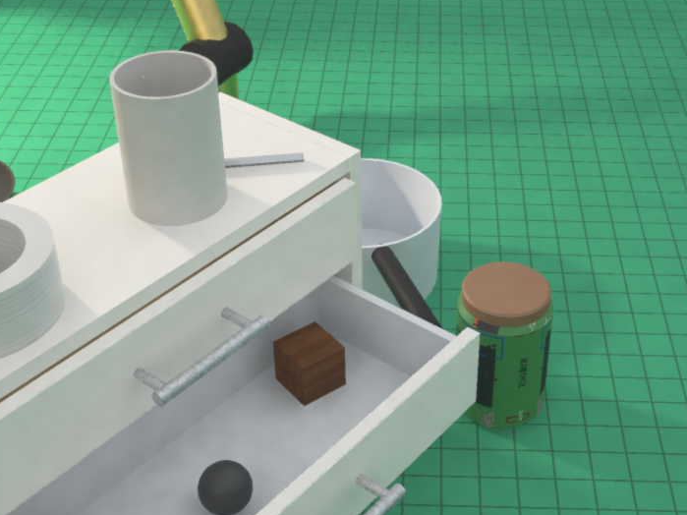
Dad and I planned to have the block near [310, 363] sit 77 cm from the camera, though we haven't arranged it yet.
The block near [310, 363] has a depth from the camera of 92.2 cm.
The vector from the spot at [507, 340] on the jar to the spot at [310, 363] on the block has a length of 18.5 cm.
